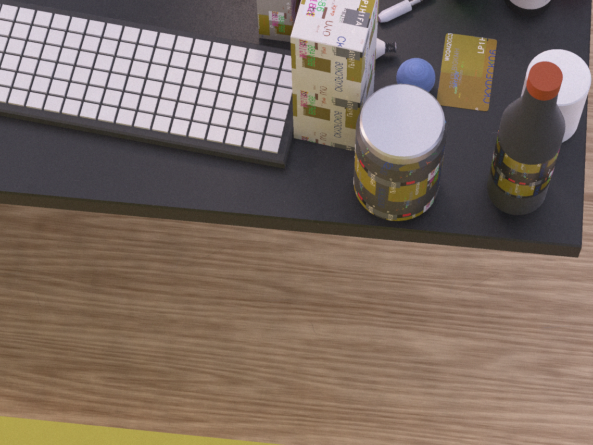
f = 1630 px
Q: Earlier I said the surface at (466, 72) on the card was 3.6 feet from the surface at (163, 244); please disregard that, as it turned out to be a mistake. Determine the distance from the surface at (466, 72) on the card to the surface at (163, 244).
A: around 2.6 feet
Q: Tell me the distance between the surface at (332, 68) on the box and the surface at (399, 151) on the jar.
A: around 0.3 feet
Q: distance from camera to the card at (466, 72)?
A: around 5.5 feet
